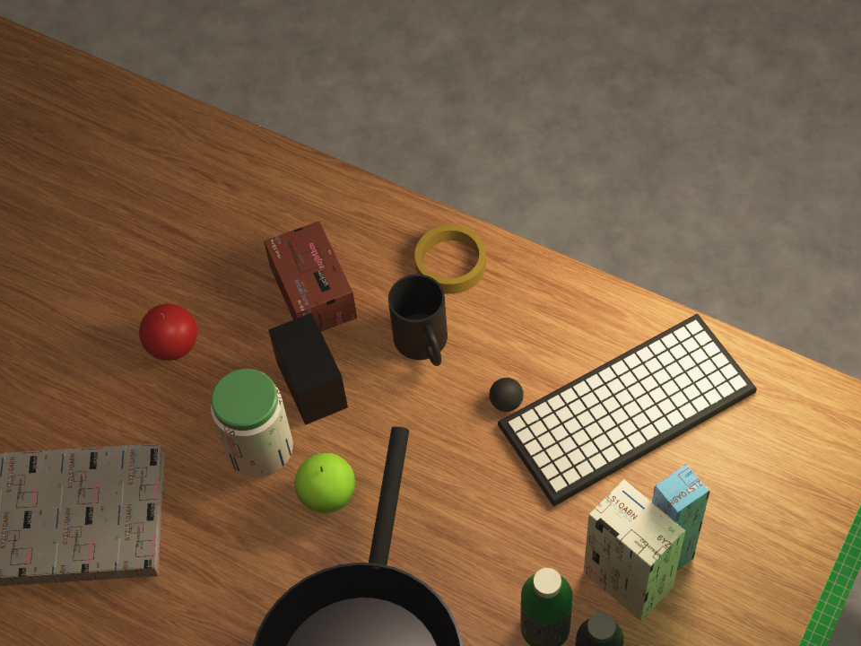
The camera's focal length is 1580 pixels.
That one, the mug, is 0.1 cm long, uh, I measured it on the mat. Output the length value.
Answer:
About 0.1 m, going by the photo. Is 0.1 cm a typo?
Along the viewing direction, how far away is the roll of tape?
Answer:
2.1 m.
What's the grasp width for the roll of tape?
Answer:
0.1 m.
